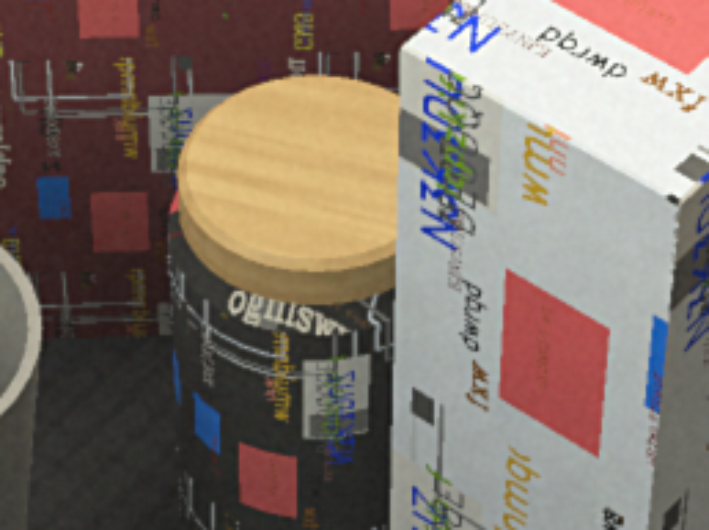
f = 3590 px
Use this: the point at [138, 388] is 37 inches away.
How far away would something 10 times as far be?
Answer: 370 inches
